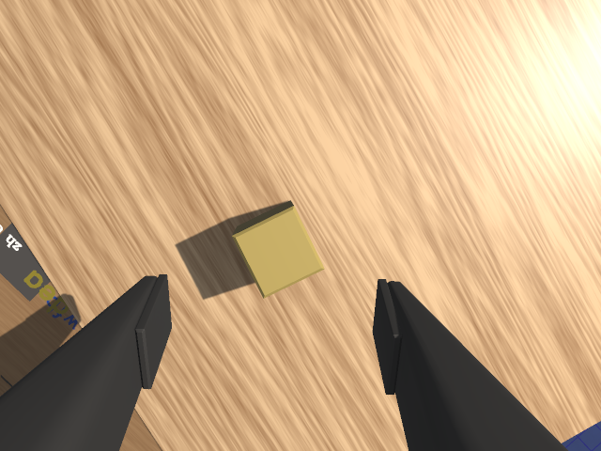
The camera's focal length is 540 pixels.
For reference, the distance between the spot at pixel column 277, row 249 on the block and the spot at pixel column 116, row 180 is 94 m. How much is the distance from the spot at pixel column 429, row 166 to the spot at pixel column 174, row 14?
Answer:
Approx. 147 mm
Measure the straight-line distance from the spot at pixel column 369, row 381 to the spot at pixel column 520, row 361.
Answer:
Approx. 81 mm
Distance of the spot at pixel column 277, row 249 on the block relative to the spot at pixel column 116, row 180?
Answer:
Roughly 94 mm. The 94 m figure must have the wrong number or unit.
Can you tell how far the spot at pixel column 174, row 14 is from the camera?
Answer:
Approx. 262 mm
